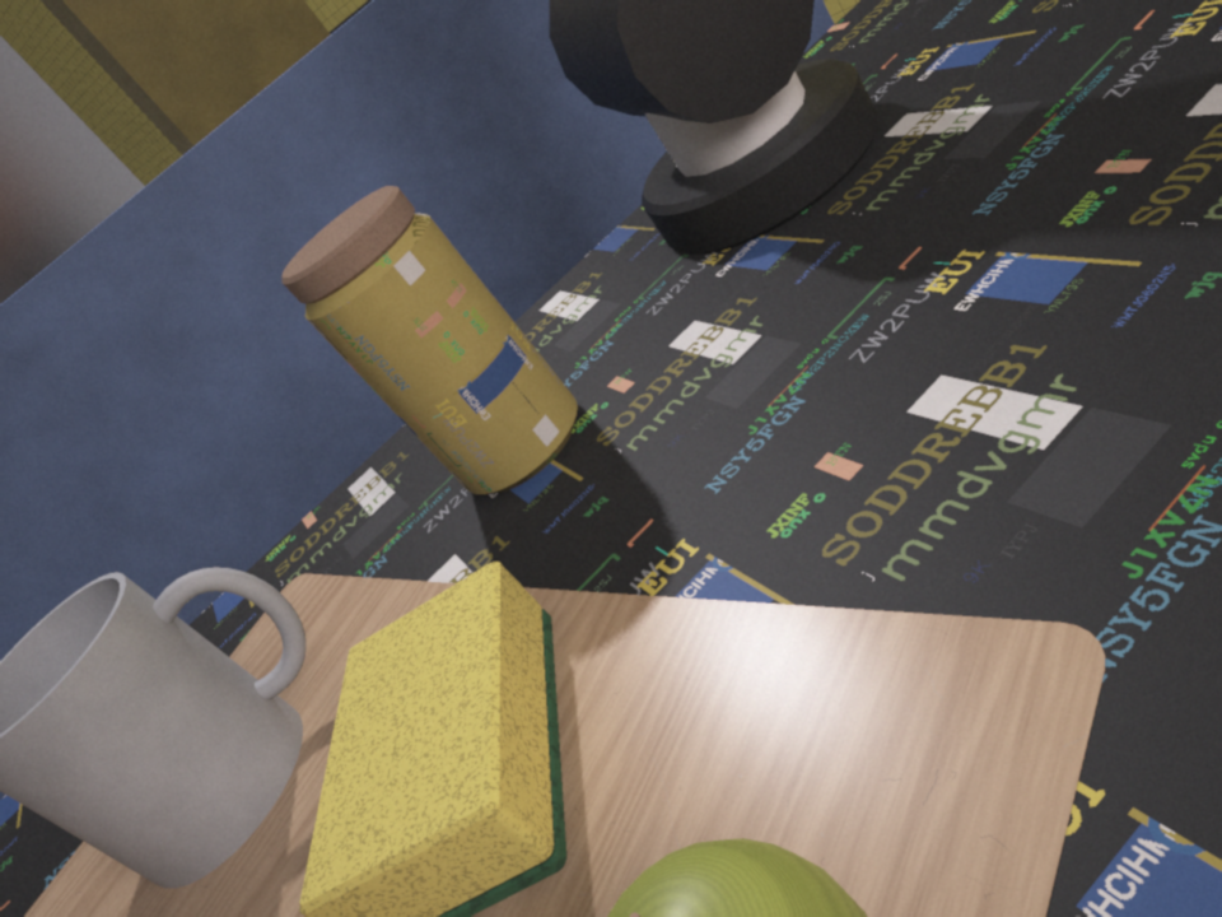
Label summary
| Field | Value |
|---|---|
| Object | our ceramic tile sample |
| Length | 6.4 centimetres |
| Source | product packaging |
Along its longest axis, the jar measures 14.9 centimetres.
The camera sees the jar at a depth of 42.6 centimetres.
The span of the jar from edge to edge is 7 centimetres.
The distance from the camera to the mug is 36.6 centimetres.
